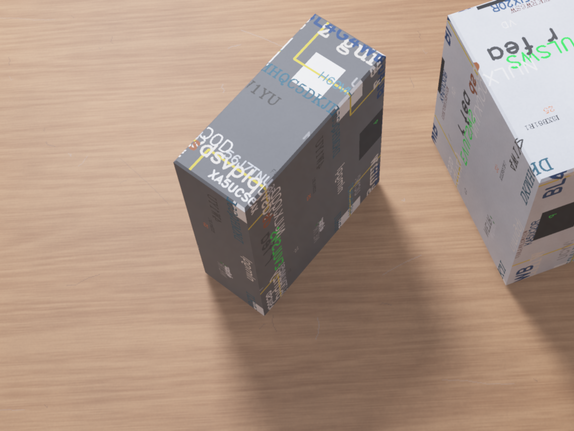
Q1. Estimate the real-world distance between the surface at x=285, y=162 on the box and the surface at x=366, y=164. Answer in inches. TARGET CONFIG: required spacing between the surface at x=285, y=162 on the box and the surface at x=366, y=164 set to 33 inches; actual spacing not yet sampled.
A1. 2.8 inches

